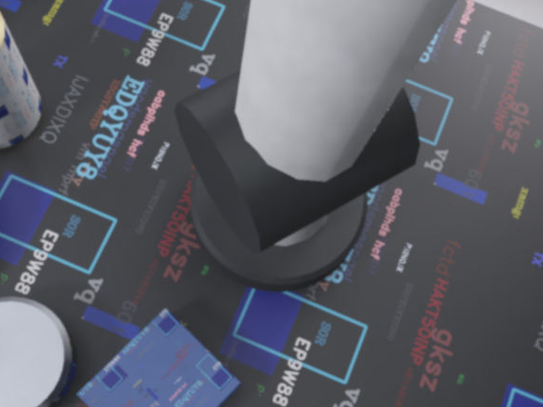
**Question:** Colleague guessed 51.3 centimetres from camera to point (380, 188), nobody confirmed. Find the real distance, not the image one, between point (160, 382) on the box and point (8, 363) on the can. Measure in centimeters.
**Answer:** approximately 10.1 centimetres

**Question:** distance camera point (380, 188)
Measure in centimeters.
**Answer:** approximately 60.7 centimetres

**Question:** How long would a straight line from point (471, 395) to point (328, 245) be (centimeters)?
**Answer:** approximately 15.2 centimetres

